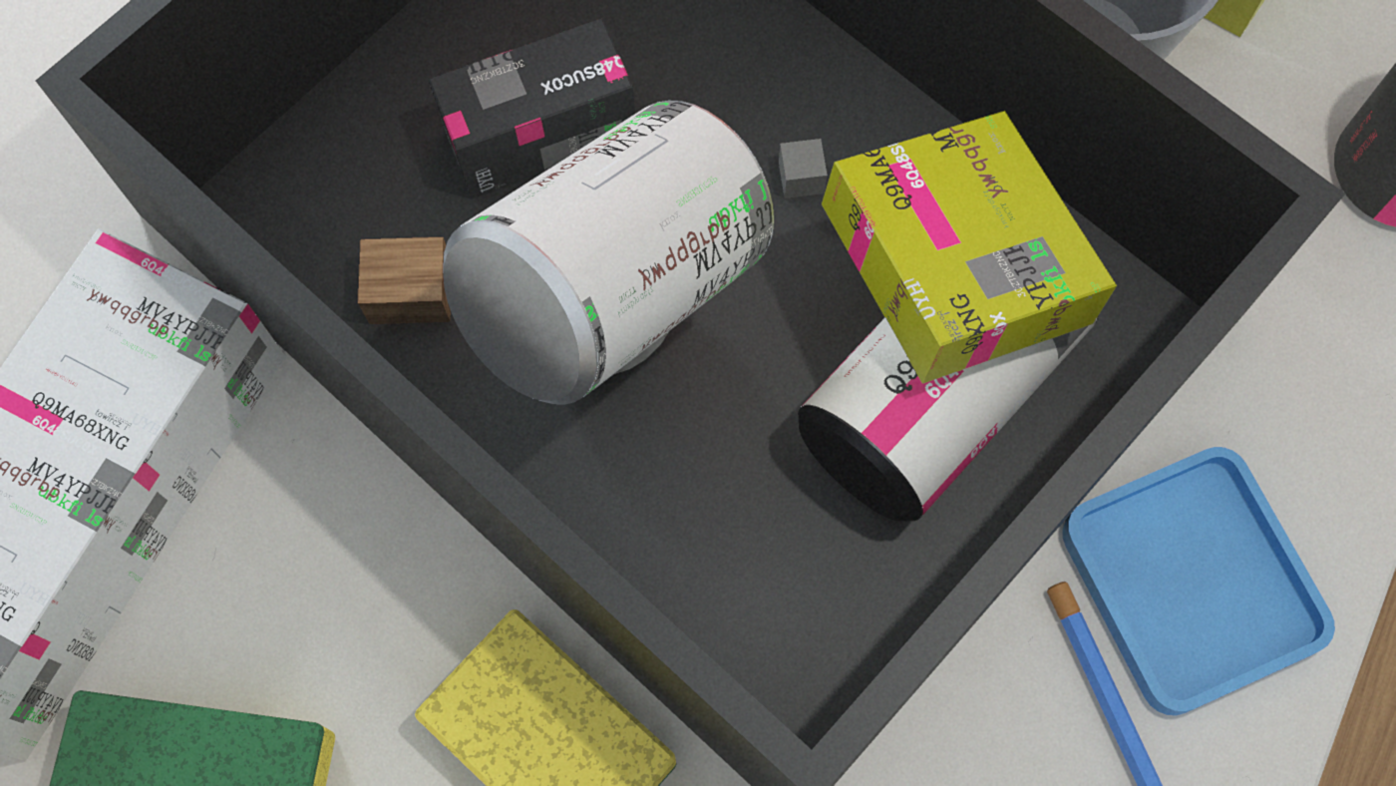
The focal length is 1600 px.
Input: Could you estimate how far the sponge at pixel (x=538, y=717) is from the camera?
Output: The z-distance from the camera to the sponge at pixel (x=538, y=717) is 631 millimetres.
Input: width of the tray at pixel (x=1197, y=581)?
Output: The physical width of the tray at pixel (x=1197, y=581) comes out to 86 millimetres.
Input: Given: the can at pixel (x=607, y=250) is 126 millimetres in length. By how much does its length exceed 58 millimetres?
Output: That comes to 68 millimetres.
